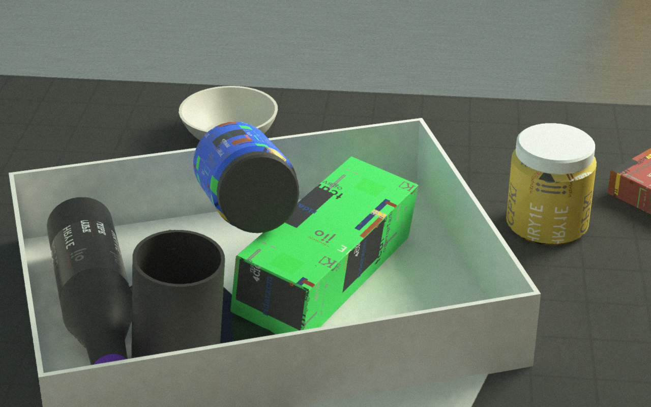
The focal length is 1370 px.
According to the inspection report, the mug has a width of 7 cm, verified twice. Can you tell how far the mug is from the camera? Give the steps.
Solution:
True span: about 7.0 cm (as stated)
Opposite edges: (132, 294), (223, 294)
Span in pixels = 223 - 132 = 91 px
Depth = focal length * true span / span in pixels = 1370 * 7.0 / 91 = 105.4 cm
